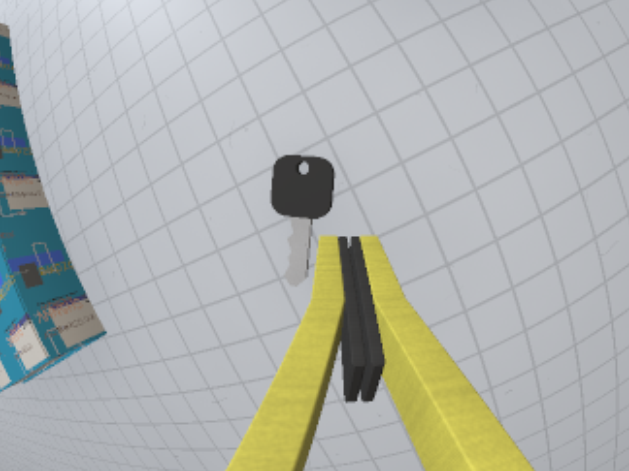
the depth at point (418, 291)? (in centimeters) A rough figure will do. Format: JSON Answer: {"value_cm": 10}
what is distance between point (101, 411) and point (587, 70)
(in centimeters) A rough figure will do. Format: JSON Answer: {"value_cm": 27}
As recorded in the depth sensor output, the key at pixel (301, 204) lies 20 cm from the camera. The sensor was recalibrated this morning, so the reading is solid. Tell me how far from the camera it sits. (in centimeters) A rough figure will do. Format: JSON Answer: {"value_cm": 20}
